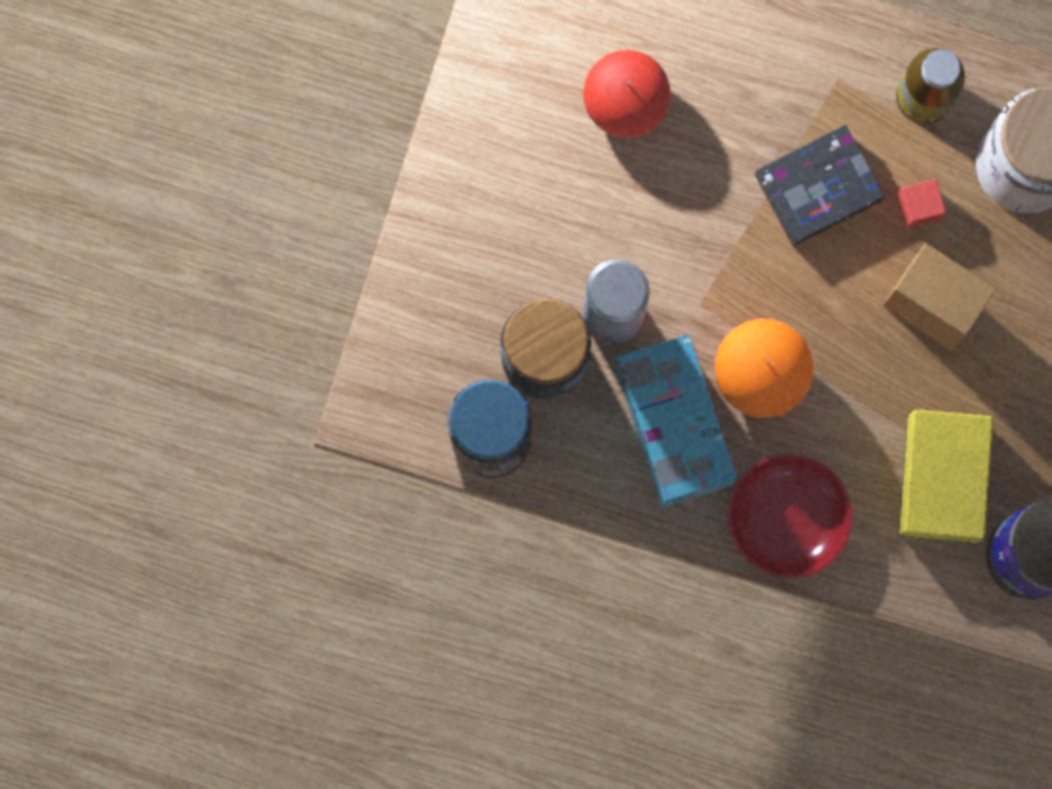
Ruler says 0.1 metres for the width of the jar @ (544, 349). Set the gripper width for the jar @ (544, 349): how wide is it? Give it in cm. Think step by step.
Actual size = 10.0 cm, as given
Answer: 10.0 cm
